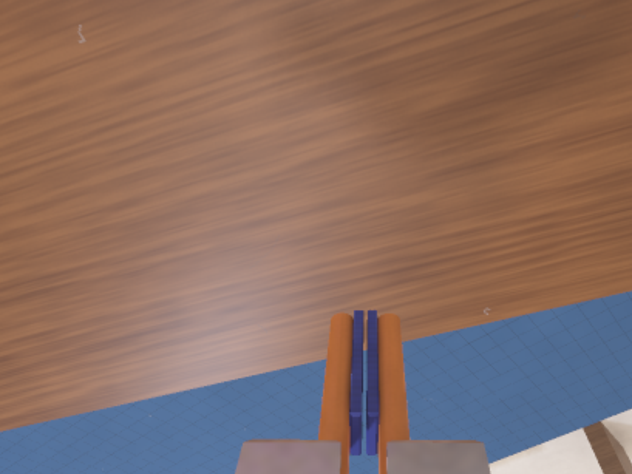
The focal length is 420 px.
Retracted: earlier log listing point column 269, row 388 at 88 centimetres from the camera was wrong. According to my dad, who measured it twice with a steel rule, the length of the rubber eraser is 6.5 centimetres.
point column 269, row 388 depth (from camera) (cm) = 23.7
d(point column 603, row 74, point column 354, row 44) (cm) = 8.3
